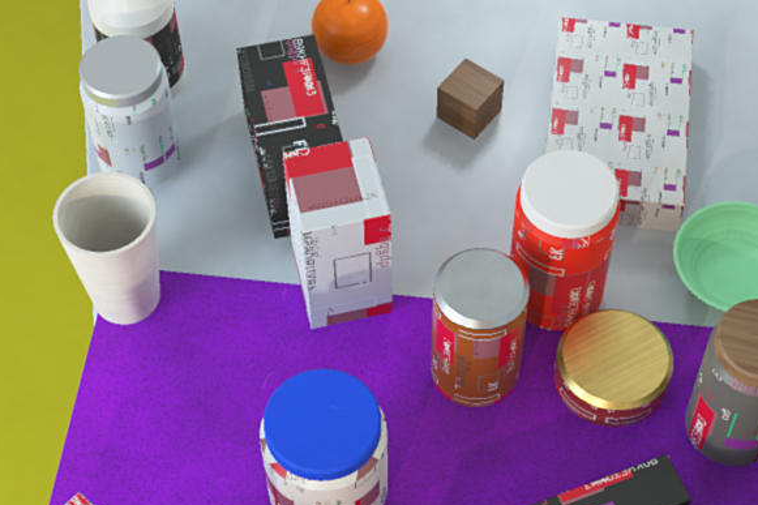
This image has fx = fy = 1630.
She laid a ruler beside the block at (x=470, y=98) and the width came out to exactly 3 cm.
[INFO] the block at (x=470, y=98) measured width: 3 cm
